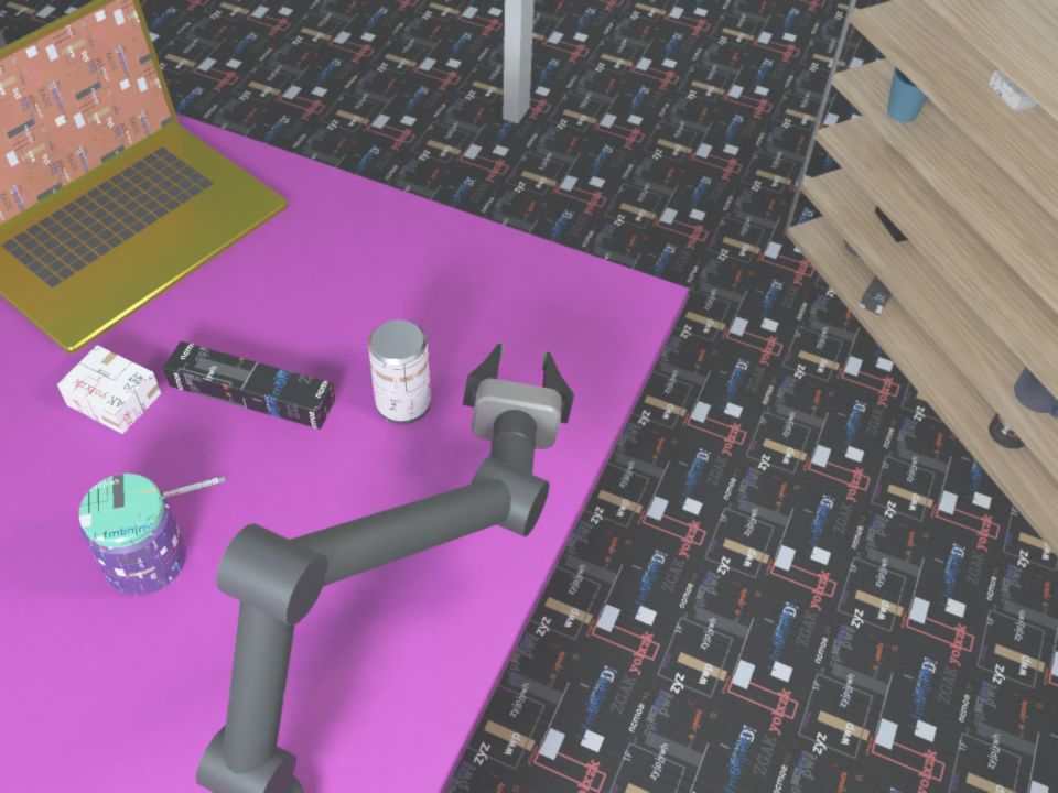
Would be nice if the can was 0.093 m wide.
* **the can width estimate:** 0.063 m
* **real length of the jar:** 0.13 m
